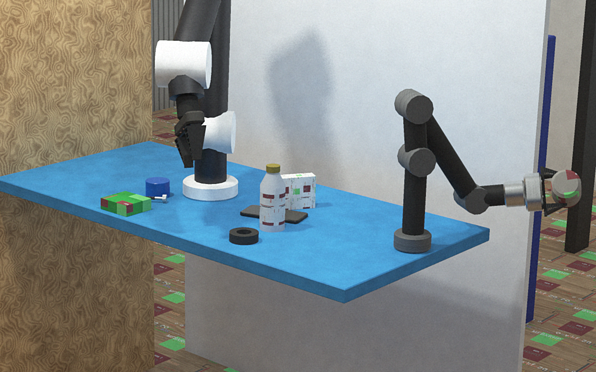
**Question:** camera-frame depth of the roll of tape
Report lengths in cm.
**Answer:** The range from the camera to the roll of tape is 261 centimetres.

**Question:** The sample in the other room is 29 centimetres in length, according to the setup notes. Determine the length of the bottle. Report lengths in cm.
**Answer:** The longest visible dimension of the bottle is 15 centimetres.

